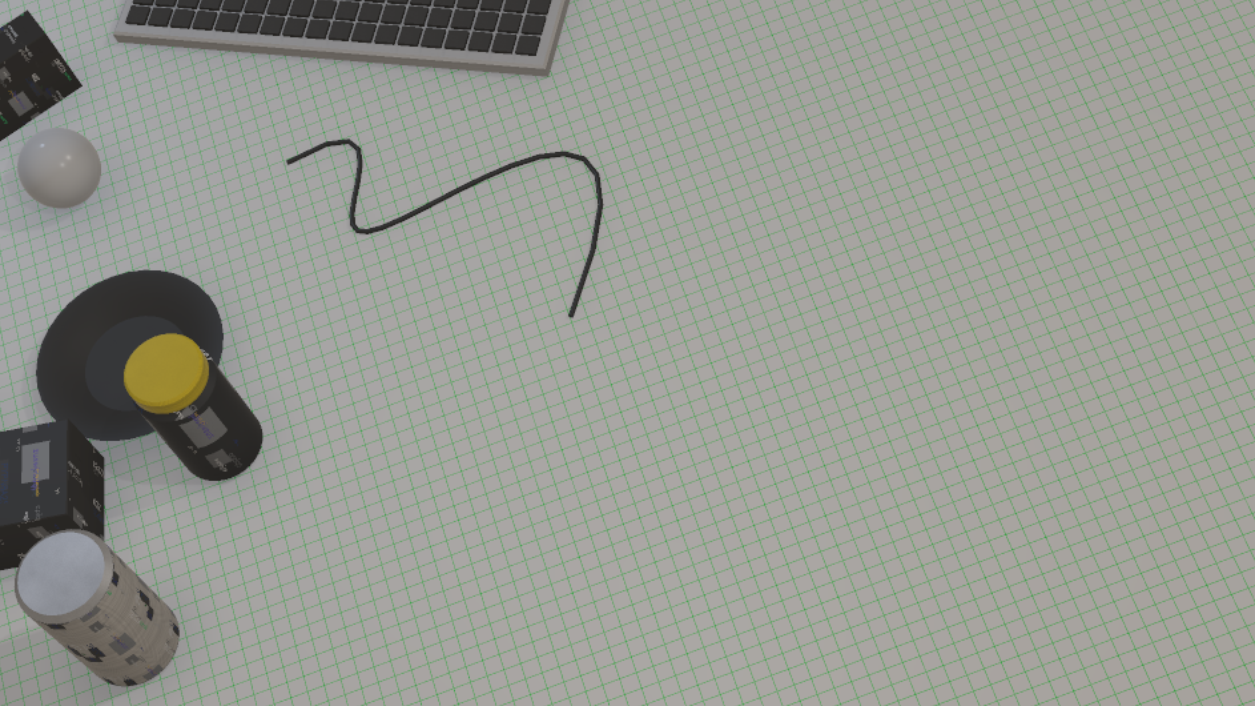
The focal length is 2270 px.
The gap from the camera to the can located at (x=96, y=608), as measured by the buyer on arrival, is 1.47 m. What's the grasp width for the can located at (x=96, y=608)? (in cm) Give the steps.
Depth = 147.0 cm (your figure)
Edges: (62, 643), (133, 572)
Apparent size = sqrt((133 - 62)^2 + (643 - 572)^2) = 100 px
Physical size = depth * apparent size / focal length = 147.0 * 100 / 2270 = 6.5 cm
